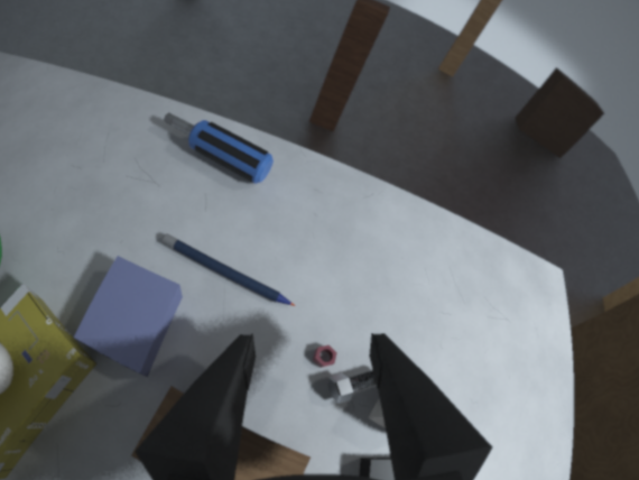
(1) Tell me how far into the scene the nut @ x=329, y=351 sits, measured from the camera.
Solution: 20.4 cm.
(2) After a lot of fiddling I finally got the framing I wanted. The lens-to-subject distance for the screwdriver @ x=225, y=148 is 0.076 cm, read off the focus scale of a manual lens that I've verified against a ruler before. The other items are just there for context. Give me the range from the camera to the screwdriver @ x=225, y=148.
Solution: I think there's been a mix-up: it looks like 23.4 cm, not 0.076 cm.
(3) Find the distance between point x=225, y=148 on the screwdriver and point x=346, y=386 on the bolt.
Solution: 18.3 cm.
